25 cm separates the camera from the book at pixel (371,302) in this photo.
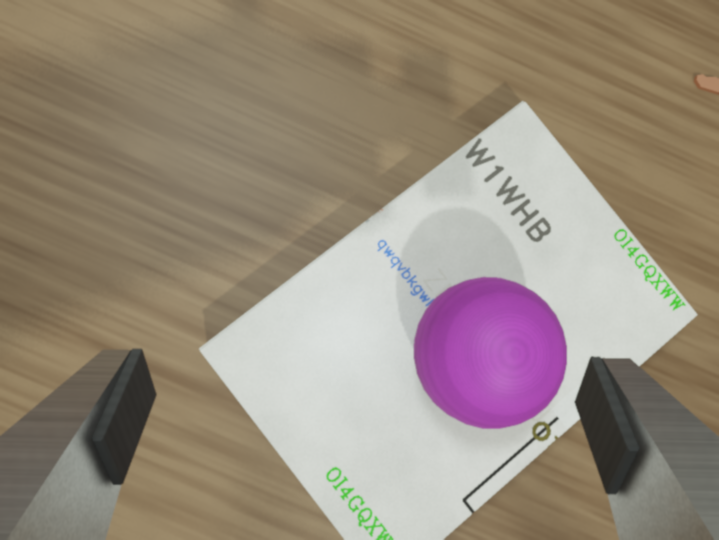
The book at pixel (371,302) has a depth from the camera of 25 cm.
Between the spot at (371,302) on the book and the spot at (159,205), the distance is 11 cm.
